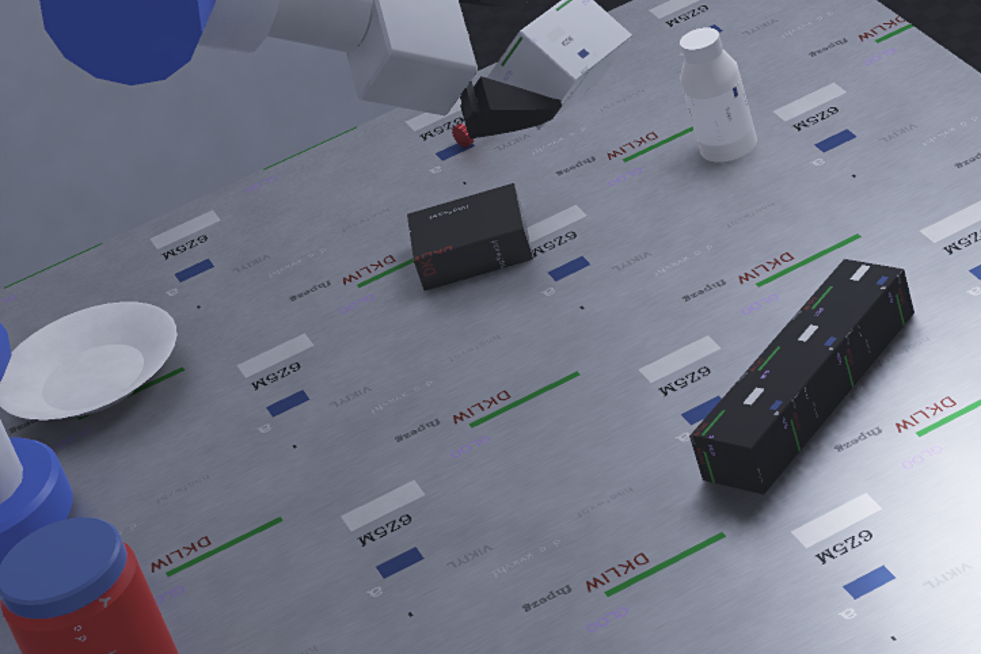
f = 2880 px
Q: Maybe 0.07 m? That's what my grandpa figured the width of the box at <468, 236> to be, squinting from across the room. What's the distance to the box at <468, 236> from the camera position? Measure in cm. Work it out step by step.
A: Physical span ≈ 8.5 cm
Endpoints: (413, 253), (523, 220)
Span in the image = √((523 - 413)² + (253 - 220)²) = 115 px
Depth = focal length × physical span / span in the image = 2880 × 8.5 / 115 = 212.9 cm
